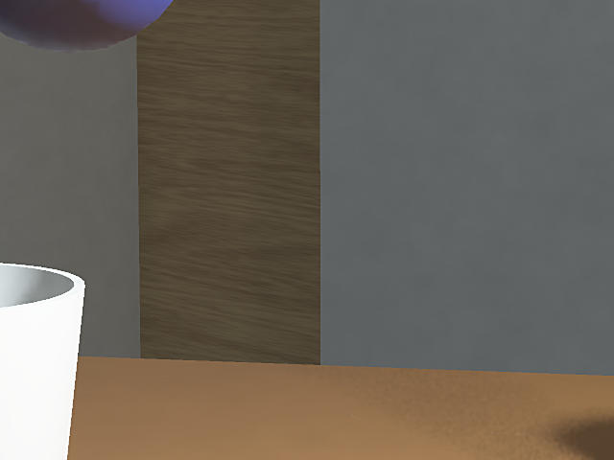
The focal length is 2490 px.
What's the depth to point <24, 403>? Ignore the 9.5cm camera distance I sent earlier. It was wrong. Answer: approximately 69.1cm
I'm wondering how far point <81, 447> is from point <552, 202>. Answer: approximately 213.5cm
